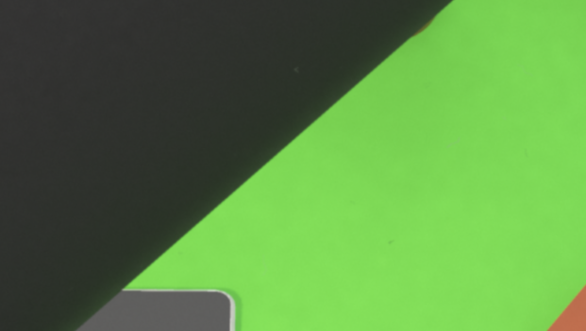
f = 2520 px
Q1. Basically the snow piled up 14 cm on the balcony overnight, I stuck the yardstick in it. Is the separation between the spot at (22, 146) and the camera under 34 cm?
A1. No.

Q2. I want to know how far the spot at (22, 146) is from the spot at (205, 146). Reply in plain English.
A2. 3.9 cm

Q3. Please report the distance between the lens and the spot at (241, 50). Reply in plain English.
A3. Close to 49.1 cm.

